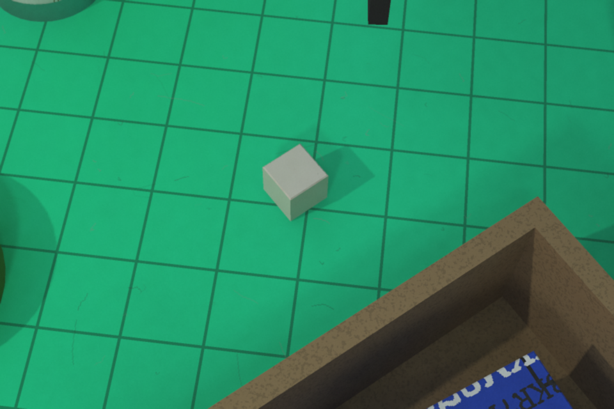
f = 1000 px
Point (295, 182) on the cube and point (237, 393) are 13.4 cm apart.
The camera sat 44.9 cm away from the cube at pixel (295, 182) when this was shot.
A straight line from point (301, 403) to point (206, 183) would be 13.5 cm long.
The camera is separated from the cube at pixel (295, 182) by 44.9 cm.
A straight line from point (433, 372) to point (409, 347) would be 2.2 cm long.
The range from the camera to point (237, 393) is 35.2 cm.
